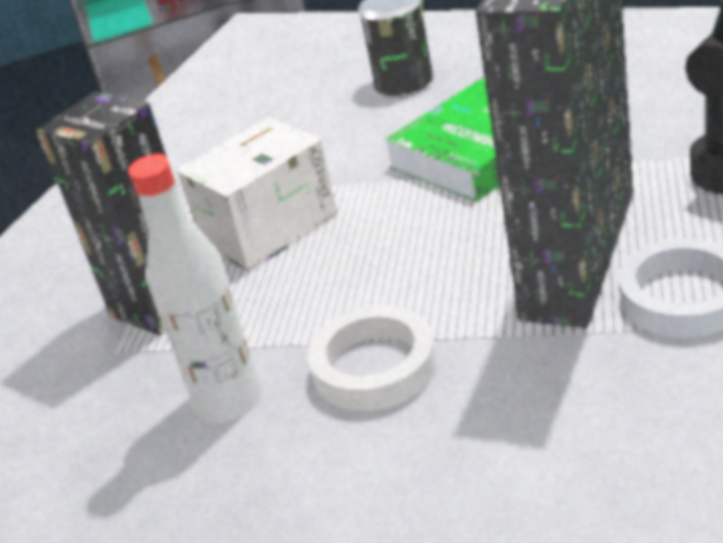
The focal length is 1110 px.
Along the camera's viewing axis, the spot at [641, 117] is 1.185 metres out.
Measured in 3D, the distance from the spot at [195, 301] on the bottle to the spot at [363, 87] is 0.59 metres.
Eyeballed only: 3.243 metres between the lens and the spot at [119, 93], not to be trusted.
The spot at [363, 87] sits 1.365 metres from the camera.
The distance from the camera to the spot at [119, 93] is 3.159 metres.
